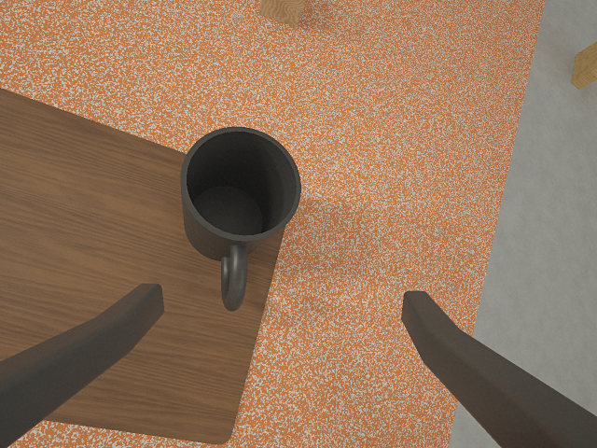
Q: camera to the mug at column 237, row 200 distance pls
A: Depth: 26.7 cm.
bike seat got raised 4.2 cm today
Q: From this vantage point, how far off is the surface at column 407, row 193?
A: I'd estimate 33.1 cm.
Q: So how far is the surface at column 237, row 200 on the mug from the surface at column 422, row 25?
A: I'd say 32.8 cm.
